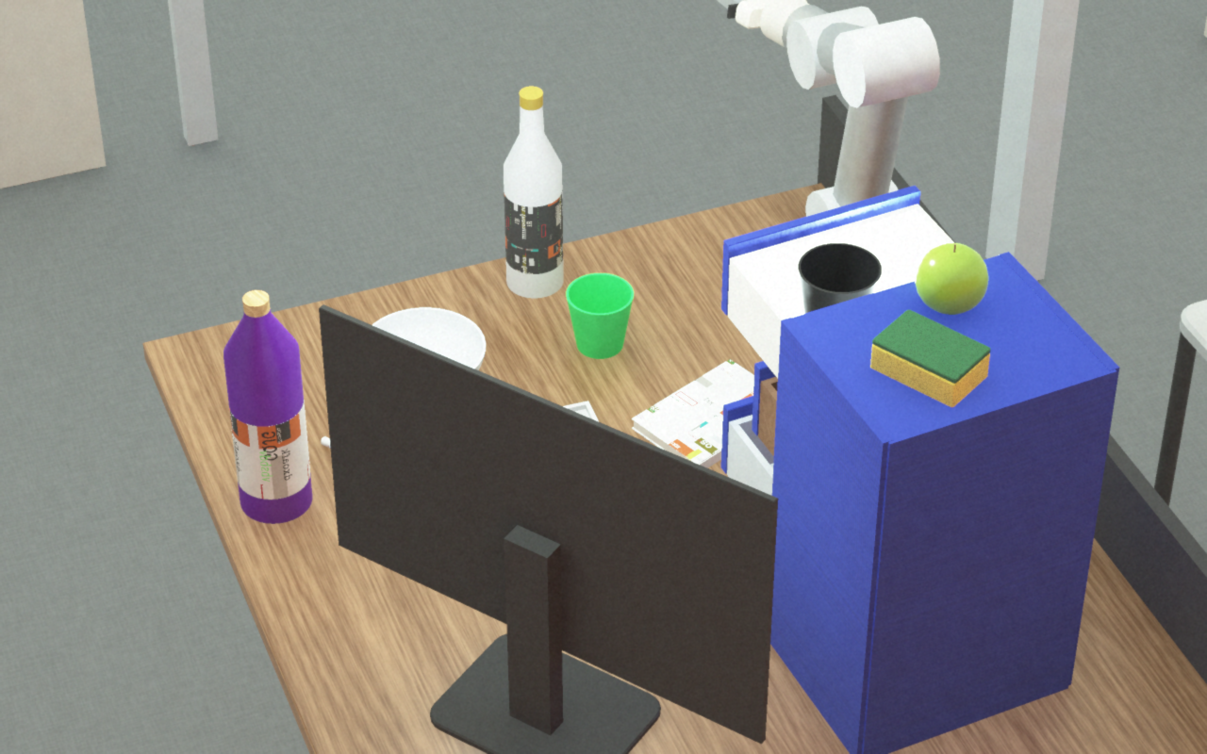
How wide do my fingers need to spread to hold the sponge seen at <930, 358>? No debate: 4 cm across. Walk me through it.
True size ≈ 4.0 cm (given)
So the width is 4.0 cm.
